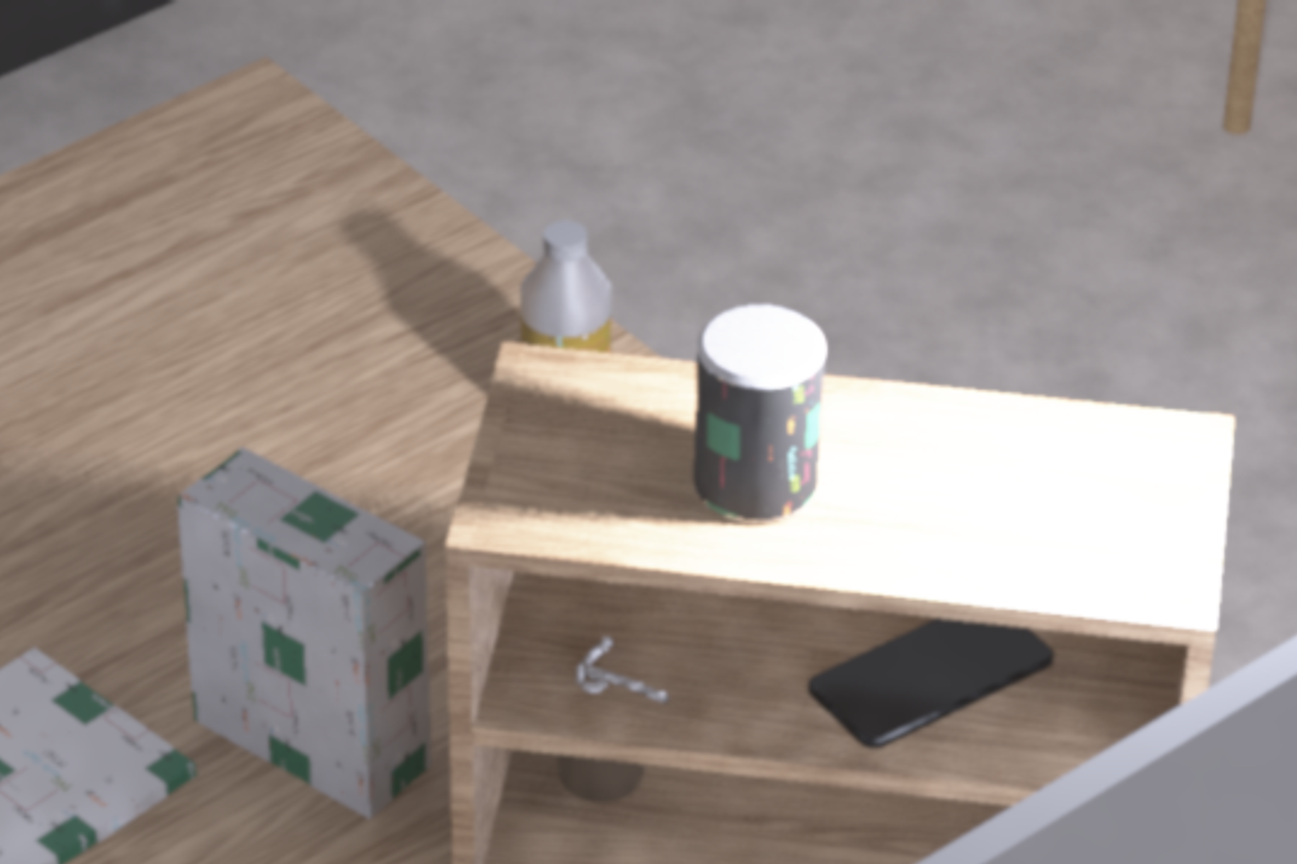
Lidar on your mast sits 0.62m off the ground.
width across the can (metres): 0.07
